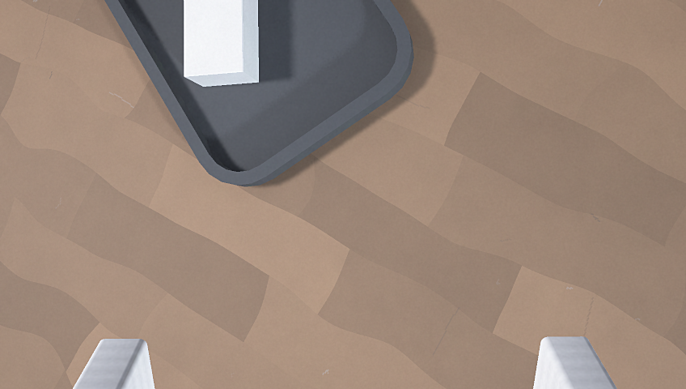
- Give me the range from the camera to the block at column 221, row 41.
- About 31.2 cm.
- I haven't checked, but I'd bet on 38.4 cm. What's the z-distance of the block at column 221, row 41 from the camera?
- The depth is 31.2 cm.
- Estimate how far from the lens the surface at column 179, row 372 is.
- Maybe 33.5 cm.
